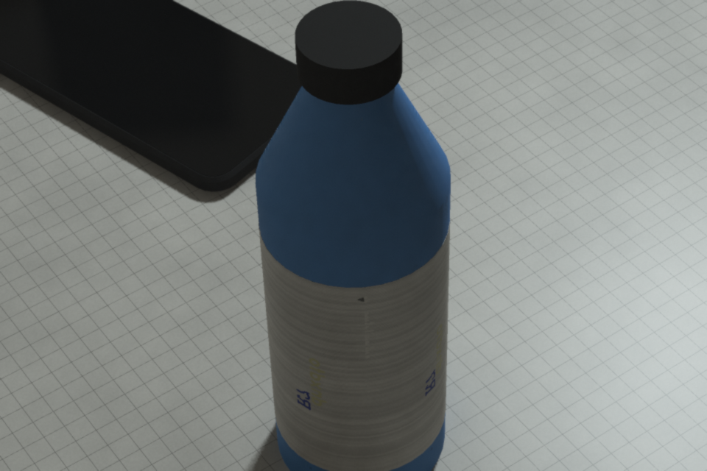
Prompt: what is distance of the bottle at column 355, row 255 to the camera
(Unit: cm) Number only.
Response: 52.2

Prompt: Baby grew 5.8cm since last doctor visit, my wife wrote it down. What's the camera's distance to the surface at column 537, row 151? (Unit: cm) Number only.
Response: 72.7

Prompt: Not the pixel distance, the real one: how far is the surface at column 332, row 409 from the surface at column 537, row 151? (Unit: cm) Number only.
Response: 19.4

